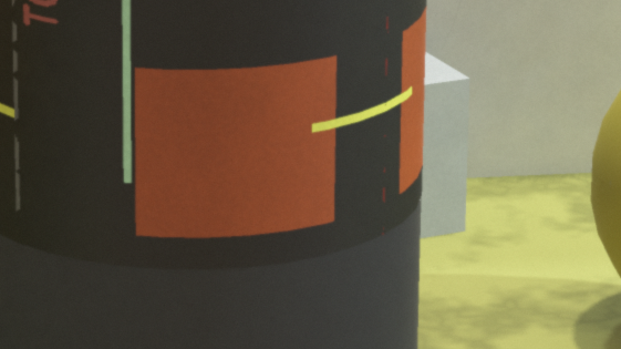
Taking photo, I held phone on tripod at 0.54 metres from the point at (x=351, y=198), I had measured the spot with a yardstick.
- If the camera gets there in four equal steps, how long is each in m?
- 0.135 metres
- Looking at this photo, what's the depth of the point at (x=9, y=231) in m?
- 0.544 metres
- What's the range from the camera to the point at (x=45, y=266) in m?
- 0.54 metres
